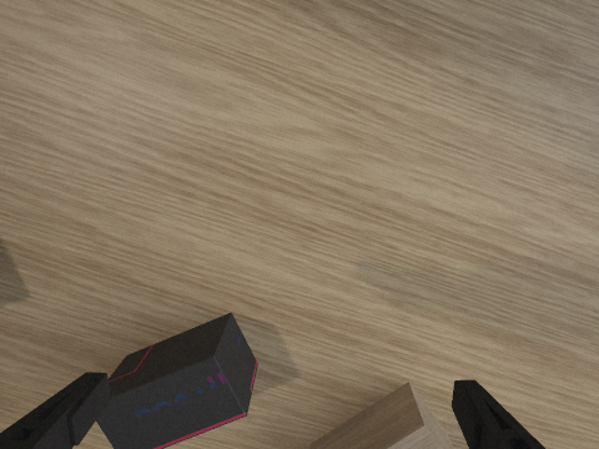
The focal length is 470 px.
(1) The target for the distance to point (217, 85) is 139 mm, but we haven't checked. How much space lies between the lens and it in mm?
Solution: 287 mm
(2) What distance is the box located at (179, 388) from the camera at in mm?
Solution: 264 mm
